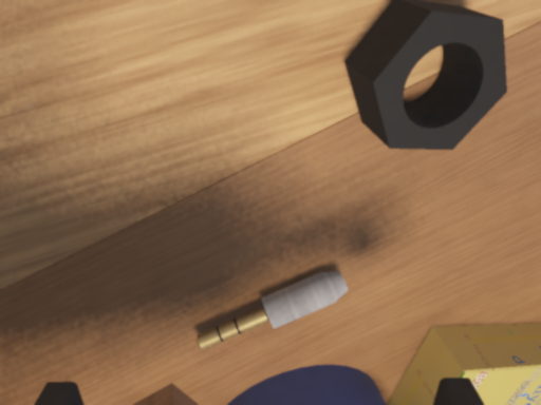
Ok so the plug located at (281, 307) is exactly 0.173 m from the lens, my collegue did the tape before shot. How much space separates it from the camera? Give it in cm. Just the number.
17.3
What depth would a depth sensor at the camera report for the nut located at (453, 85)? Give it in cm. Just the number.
14
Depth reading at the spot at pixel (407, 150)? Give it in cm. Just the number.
16.1
